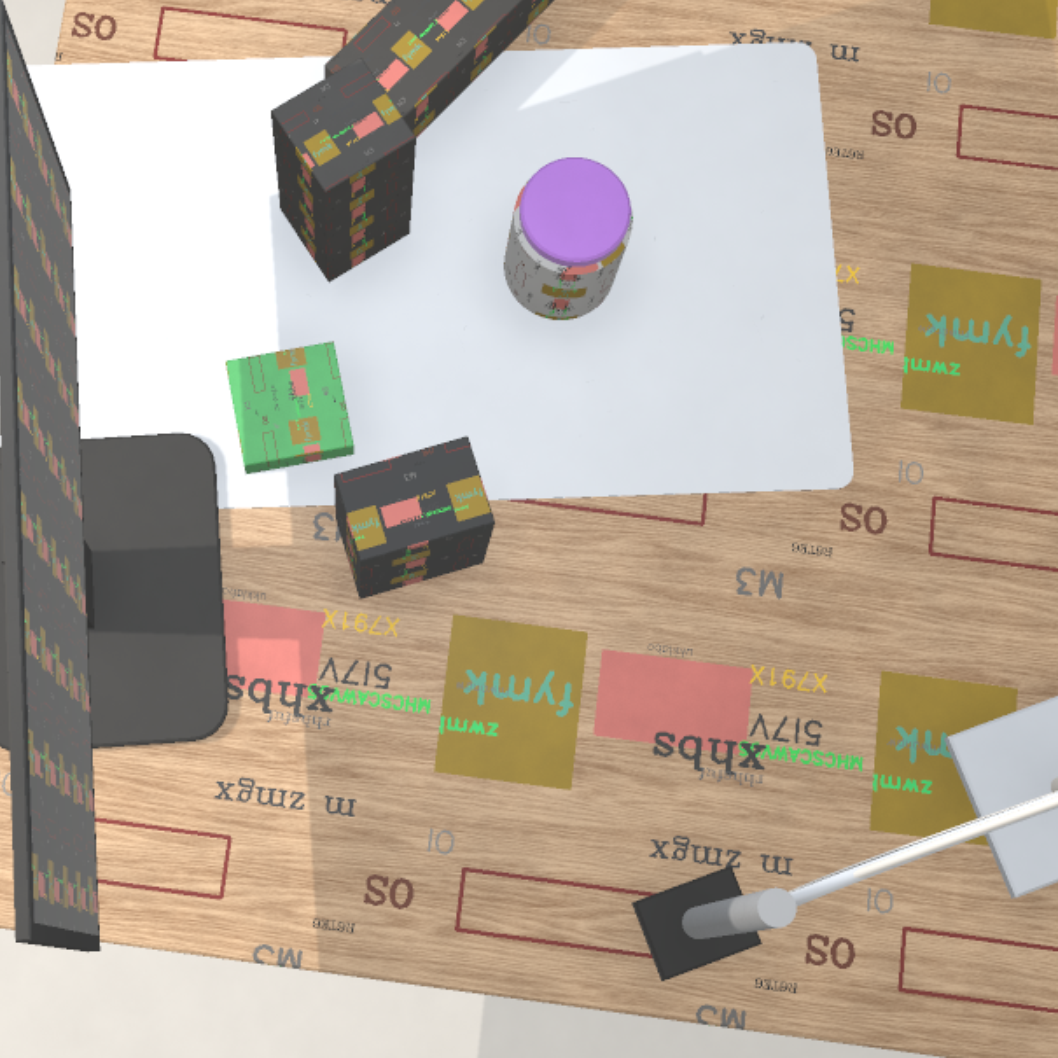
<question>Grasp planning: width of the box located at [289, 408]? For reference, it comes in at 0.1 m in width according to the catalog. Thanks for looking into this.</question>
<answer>0.1 m</answer>
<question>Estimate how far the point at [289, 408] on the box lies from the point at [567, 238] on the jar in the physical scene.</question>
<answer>0.31 m</answer>
